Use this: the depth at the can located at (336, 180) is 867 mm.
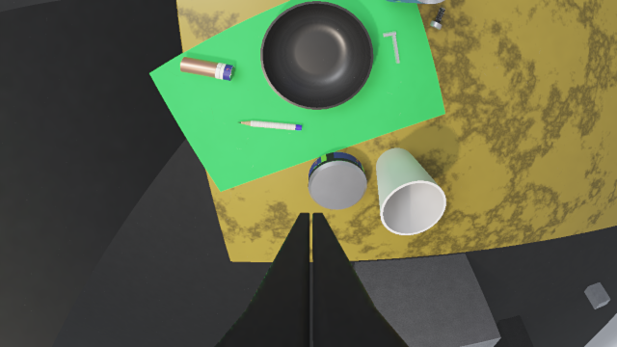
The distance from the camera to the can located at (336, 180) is 867 mm.
